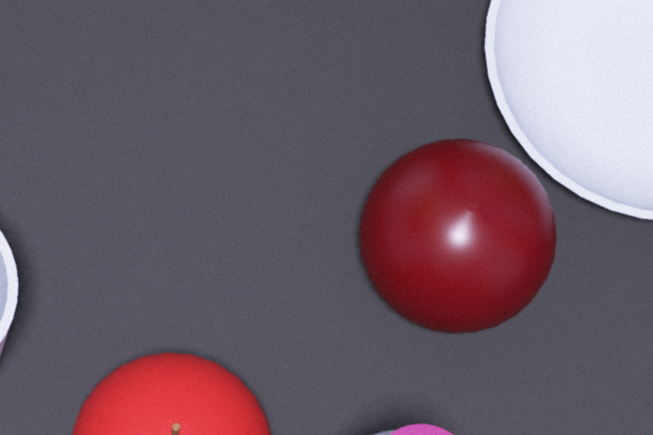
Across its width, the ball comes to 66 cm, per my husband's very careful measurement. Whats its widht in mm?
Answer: It looks closer to 66mm, so I'd double-check that 66 cm.
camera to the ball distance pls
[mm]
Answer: 816mm
